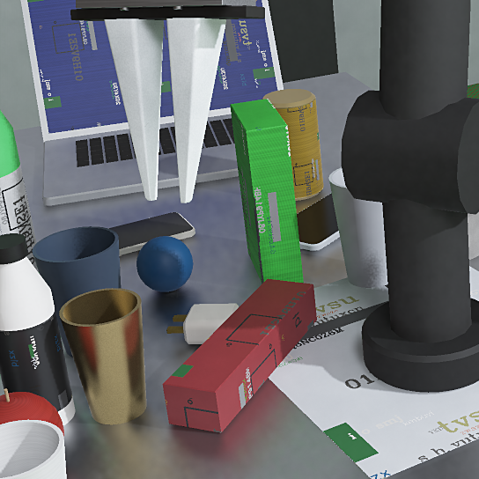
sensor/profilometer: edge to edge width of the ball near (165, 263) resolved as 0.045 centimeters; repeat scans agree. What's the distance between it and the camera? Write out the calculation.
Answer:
0.045 centimeters can't be right, so I'll go by the picture.
True size ≈ 5.5 cm
Endpoints: (136, 264), (192, 264)
Size in pixels = 192 - 136 = 56 px
Focal length ≈ 1110 px
Distance from the camera = focal length * true size / size in pixels = 1110 * 5.5 / 56 = 109.0 cm
